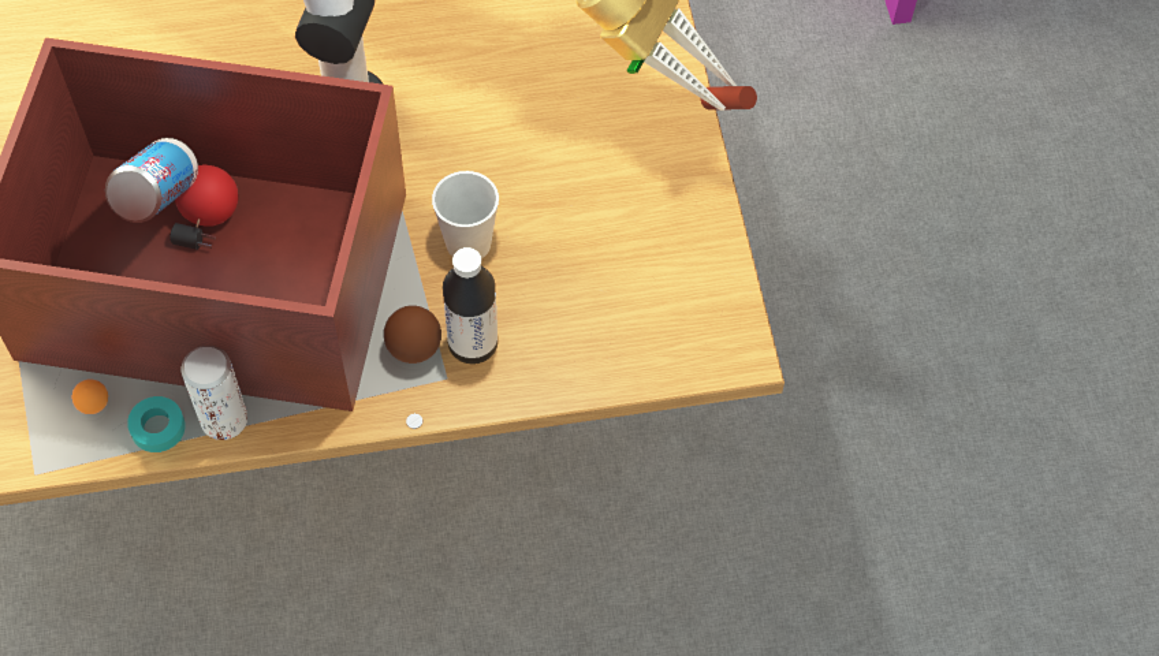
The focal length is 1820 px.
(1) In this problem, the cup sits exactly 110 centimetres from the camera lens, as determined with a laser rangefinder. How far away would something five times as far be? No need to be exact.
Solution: 550 centimetres
